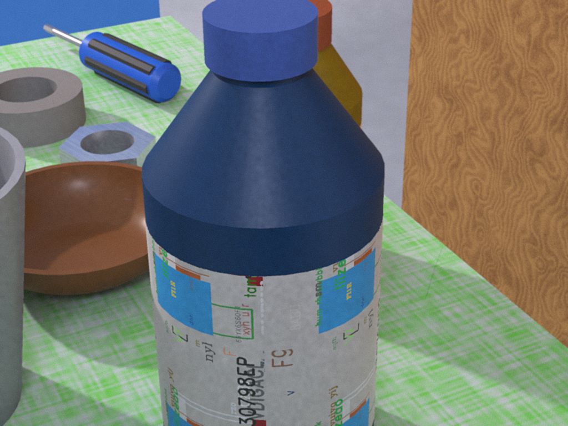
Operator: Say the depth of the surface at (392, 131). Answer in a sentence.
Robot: Seen from the camera, the surface at (392, 131) lies at a depth of 2175mm.
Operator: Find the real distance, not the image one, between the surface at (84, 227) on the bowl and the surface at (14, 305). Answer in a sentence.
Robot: Between the surface at (84, 227) on the bowl and the surface at (14, 305), the distance is 121mm.
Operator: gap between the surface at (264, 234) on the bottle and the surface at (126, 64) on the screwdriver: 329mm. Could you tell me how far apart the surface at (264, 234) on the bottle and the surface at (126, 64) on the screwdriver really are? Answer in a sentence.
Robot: The surface at (264, 234) on the bottle and the surface at (126, 64) on the screwdriver are 329mm apart.
